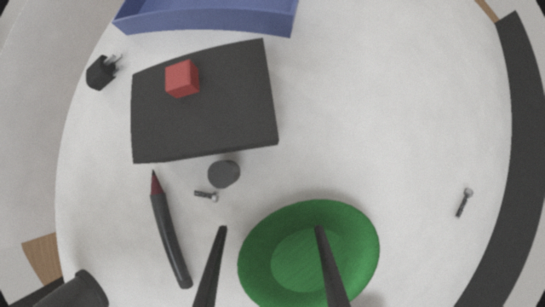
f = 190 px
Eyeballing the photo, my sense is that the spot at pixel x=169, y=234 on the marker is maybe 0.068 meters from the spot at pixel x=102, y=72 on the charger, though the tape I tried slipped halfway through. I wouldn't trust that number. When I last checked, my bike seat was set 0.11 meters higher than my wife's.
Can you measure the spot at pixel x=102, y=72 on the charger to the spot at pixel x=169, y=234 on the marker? About 0.212 meters.
